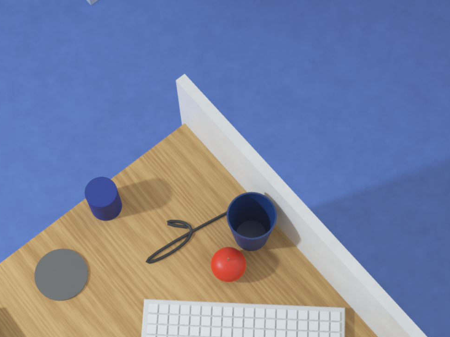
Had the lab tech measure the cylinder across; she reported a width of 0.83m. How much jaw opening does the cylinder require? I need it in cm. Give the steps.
0.83m can't be right, so I'll go by the picture.
Depth ≈ 171.0 cm
Endpoints: (88, 204), (118, 193)
Size in the image = √((118 - 88)² + (204 - 193)²) = 32 px
Focal length ≈ 960 px
Actual size = depth × size in the image / focal length = 171.0 × 32 / 960 = 5.7 cm
